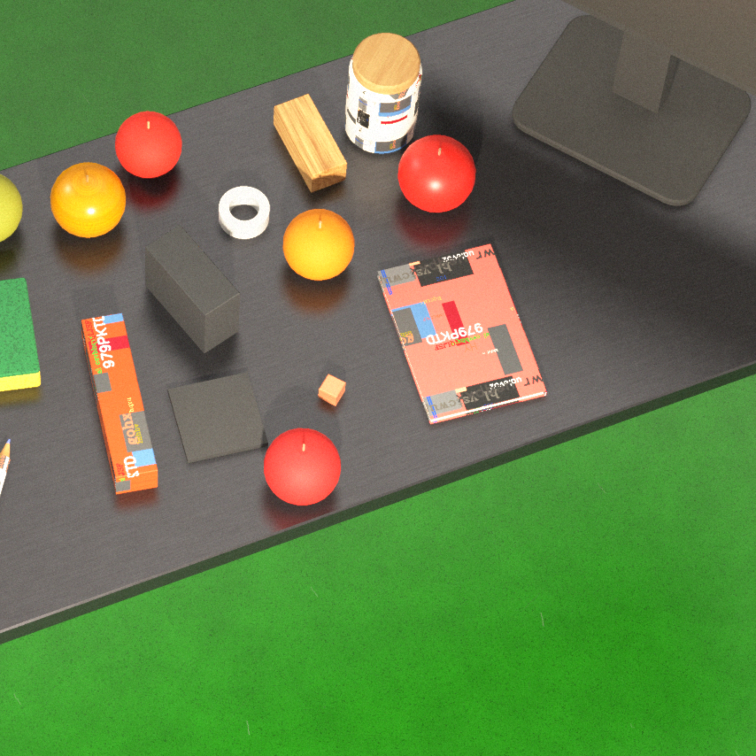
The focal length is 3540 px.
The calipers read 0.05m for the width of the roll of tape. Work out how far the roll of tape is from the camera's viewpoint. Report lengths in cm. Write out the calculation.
Actual span = 5.0 cm (your figure)
Edges: (219, 212), (268, 212)
Apparent span = 268 - 219 = 49 px
Distance from the camera = focal length * actual span / apparent span = 3540 * 5.0 / 49 = 361.2 cm
